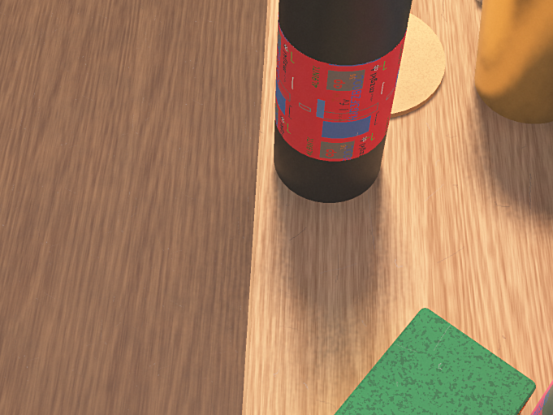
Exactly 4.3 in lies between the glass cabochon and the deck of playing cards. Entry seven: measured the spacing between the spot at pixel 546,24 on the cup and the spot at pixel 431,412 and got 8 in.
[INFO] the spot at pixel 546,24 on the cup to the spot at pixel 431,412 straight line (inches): 8
